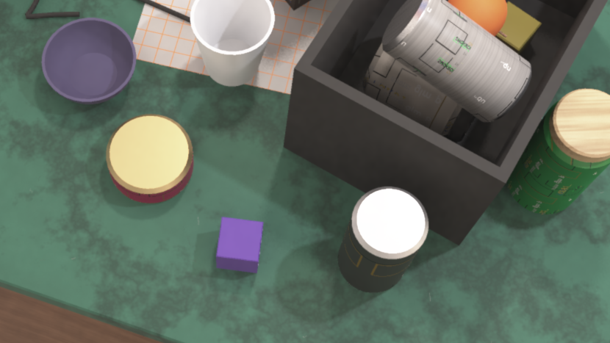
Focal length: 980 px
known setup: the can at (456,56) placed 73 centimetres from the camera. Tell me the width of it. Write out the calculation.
Distance = 73.0 cm (given)
Edge pixels: (435, 87), (479, 26)
Size in pixels = sqrt((479 - 435)^2 + (87 - 26)^2) = 75 px
True size = distance * size in pixels / focal length = 73.0 * 75 / 980 = 5.6 cm
